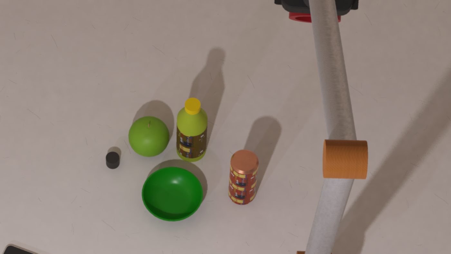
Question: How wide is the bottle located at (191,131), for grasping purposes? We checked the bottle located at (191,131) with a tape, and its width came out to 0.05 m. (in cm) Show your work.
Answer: Physical size ≈ 5.0 cm (from the question)
Answer: 5.0 cm
